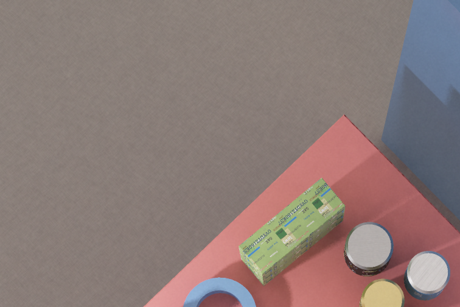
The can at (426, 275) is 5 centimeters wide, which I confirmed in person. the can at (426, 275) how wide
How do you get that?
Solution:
Real size ≈ 5.0 cm (given)
No estimate is needed, so the answer is 5.0 cm.
